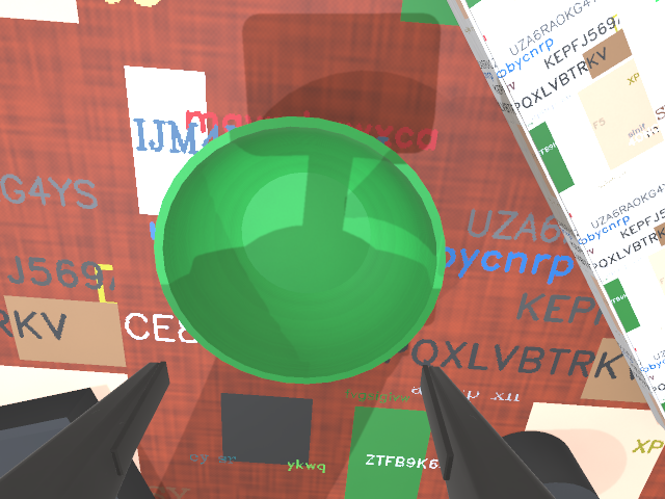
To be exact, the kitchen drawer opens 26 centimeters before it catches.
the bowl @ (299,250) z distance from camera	18 centimeters
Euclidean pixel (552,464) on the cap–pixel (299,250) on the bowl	15.5 centimeters
